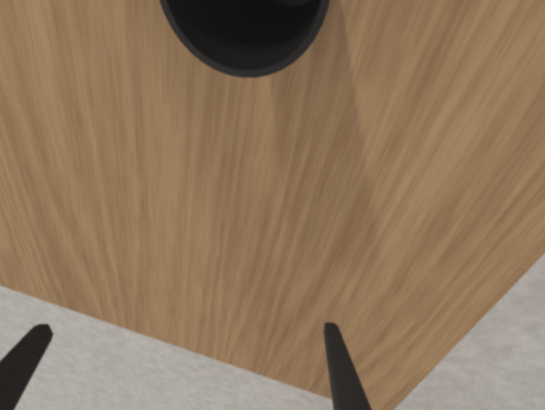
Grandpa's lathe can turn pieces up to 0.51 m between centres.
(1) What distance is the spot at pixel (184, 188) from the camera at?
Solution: 0.322 m
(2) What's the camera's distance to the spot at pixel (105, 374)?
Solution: 2.374 m
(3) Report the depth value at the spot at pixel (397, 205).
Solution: 0.28 m
